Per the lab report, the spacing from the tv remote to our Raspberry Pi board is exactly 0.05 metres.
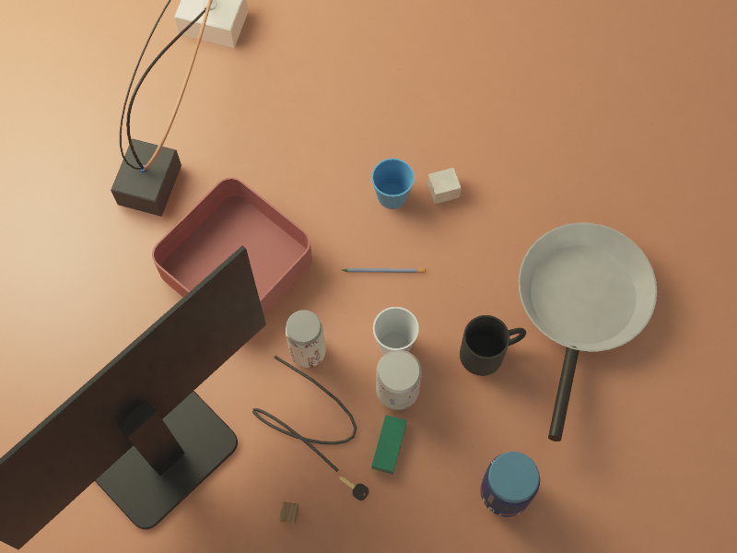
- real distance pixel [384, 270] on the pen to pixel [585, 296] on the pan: 0.36 metres
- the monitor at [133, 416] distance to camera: 1.66 metres
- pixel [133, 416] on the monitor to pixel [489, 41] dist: 1.04 metres
